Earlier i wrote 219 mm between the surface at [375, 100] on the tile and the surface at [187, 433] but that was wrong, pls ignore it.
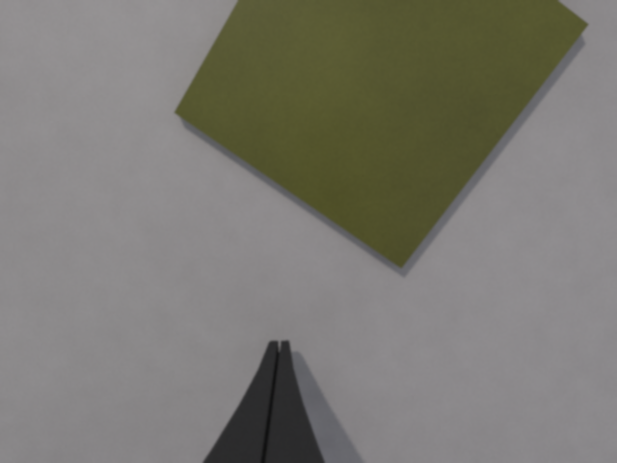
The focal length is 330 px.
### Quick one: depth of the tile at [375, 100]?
around 79 mm

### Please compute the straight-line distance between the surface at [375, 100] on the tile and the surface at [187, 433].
around 108 mm

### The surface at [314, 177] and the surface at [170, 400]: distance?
around 78 mm

